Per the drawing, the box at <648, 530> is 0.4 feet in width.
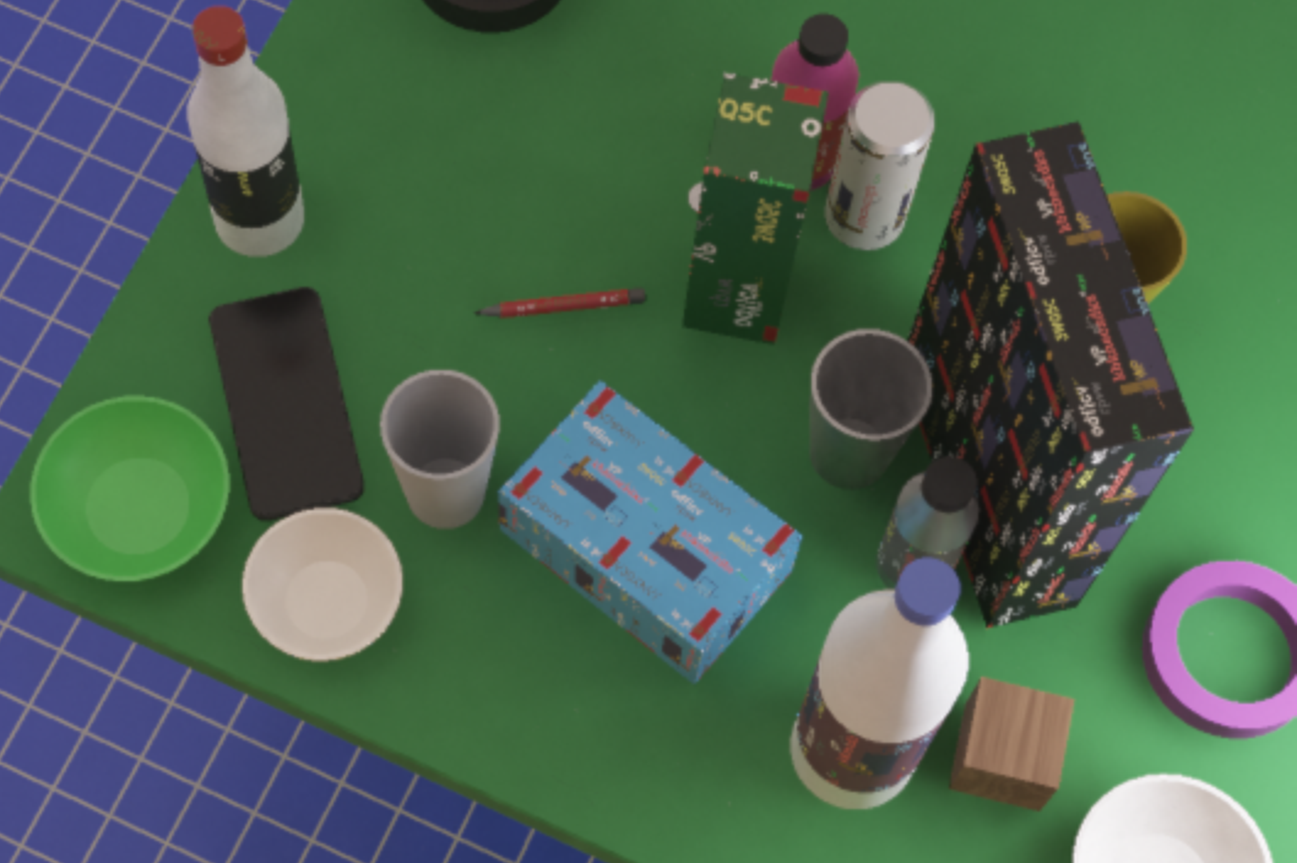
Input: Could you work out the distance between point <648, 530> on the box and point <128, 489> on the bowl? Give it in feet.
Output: Approximately 1.2 feet.
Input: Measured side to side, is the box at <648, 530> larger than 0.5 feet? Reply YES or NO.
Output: NO.
